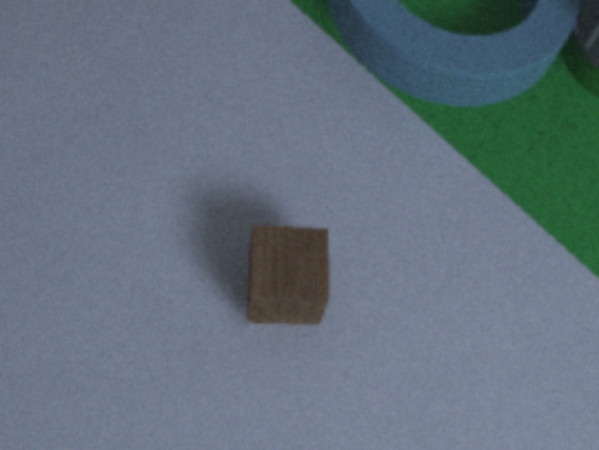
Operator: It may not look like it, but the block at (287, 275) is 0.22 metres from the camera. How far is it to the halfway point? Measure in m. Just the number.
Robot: 0.11
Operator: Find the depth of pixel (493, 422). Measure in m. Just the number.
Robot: 0.229
